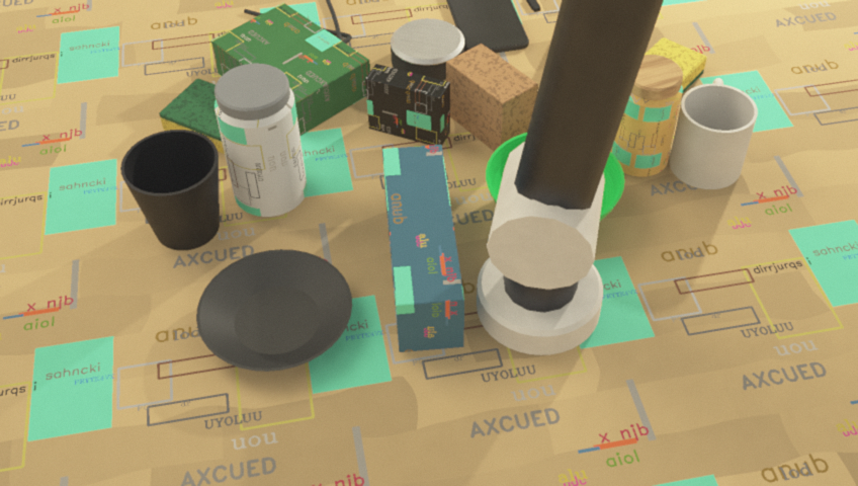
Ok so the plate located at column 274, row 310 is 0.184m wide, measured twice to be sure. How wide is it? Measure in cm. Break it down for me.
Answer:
Real size = 18.4 cm, as given
So the width is 18.4 cm.
